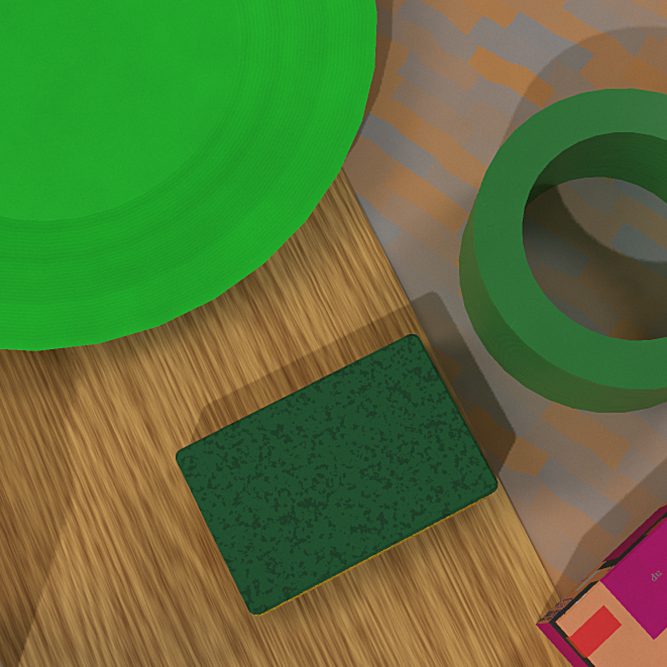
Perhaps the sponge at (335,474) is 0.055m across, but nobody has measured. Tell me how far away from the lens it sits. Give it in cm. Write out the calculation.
Actual size: about 6.3 cm
Opposite edges: (295, 392), (377, 554)
Apparent size = sqrt((377 - 295)^2 + (554 - 392)^2) = 182 px
Focal length: about 1370 px
Depth = focal length * actual size / apparent size = 1370 * 6.3 / 182 = 47.4 cm
